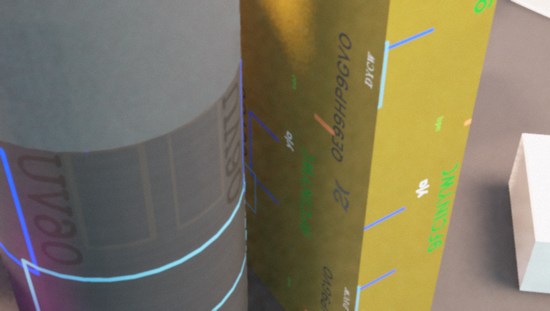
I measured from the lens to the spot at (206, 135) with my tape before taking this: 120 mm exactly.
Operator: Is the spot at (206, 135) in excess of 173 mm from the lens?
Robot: no
